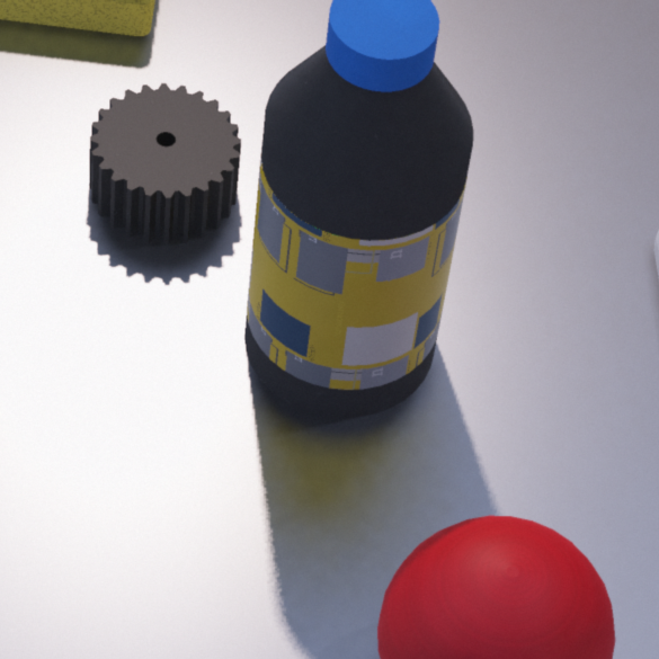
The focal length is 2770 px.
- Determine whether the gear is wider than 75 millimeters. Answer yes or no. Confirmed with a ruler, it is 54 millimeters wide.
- no
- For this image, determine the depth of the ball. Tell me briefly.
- That's 864 millimeters.
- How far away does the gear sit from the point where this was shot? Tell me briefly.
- The depth is 1005 millimeters.
